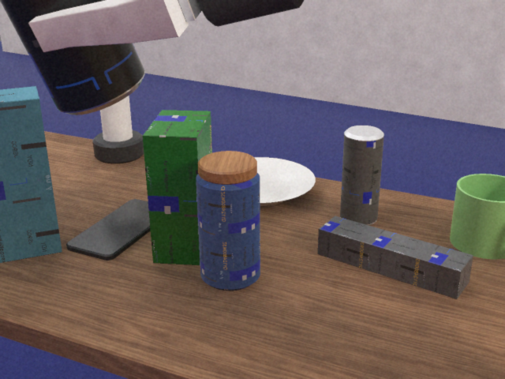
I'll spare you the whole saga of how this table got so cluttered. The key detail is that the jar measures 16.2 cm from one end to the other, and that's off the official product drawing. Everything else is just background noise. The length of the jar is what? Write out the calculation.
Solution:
Physical span = 16.2 cm (from the question)
There's nothing to calculate: the length is 16.2 cm.
